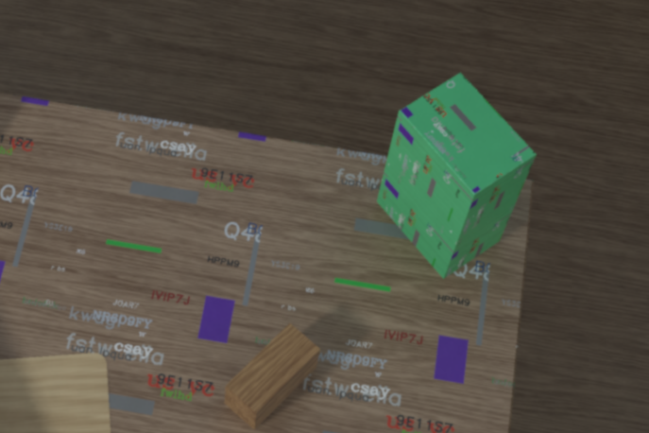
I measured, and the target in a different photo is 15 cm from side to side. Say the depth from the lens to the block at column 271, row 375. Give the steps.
Real size ≈ 4.2 cm
Opposite edges: (254, 358), (289, 393)
Size in pixels = √((289 - 254)² + (393 - 358)²) = 49 px
Focal length ≈ 1440 px
Depth = focal length × real size / size in pixels = 1440 × 4.2 / 49 = 123.4 cm
